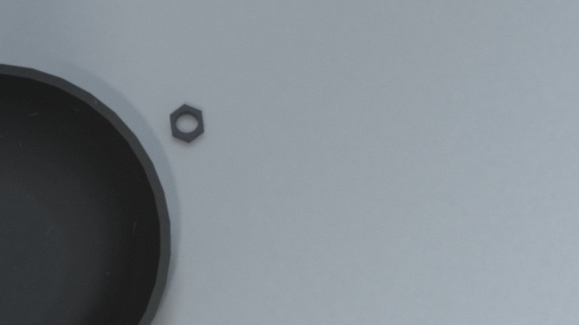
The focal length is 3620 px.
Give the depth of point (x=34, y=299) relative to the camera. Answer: ~106.2 centimeters
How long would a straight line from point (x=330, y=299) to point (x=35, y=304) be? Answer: ~8.7 centimeters
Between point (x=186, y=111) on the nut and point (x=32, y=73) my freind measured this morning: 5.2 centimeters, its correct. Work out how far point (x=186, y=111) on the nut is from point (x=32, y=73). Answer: 5.2 centimeters
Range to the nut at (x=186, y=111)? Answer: ~108.3 centimeters
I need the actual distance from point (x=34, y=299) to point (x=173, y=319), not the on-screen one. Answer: ~4.2 centimeters
